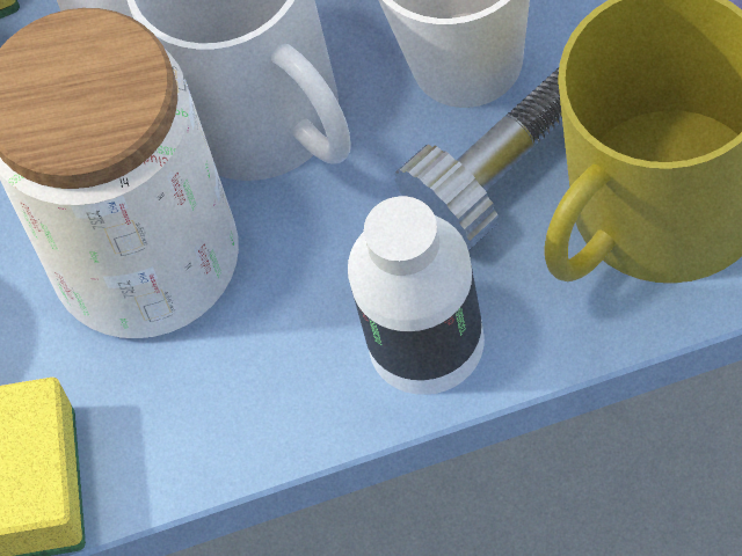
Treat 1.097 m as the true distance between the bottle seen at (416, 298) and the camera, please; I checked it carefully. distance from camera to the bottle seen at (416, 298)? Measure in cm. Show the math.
Depth: about 109.7 cm (as stated)
Answer: 109.7 cm
